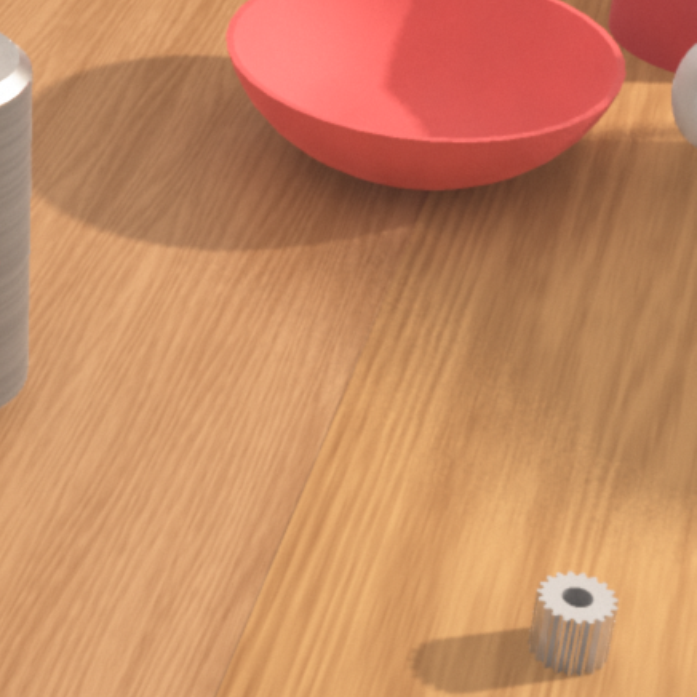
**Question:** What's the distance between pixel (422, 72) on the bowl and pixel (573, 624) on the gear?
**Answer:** 0.363 m.

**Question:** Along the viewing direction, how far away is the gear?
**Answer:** 0.614 m.

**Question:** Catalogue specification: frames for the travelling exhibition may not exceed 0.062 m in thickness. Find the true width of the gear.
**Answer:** 0.022 m.

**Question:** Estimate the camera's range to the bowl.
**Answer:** 0.927 m.

